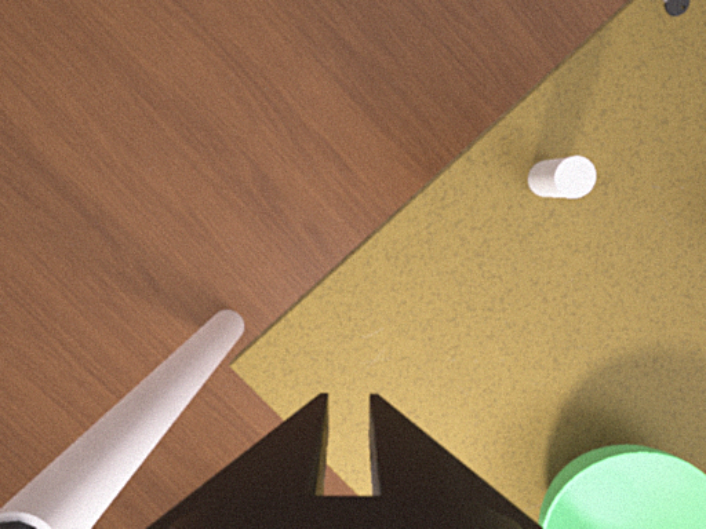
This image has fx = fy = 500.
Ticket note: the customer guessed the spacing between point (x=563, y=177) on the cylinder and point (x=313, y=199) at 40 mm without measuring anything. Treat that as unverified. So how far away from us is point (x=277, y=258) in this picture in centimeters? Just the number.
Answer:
134.1
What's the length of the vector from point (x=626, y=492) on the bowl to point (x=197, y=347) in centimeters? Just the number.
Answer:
82
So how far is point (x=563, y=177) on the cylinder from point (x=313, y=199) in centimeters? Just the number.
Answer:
95.2
